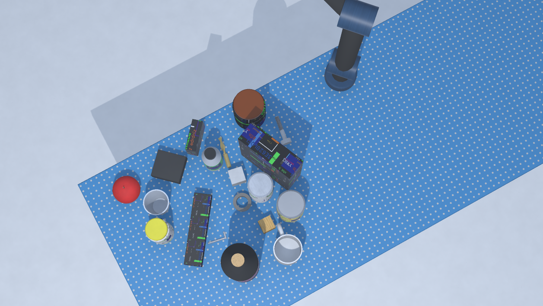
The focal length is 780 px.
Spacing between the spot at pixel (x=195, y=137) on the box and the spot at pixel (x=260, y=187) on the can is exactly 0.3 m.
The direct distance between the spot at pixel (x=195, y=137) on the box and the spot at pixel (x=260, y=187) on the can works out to 0.3 m.
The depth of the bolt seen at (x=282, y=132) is 2.8 m.
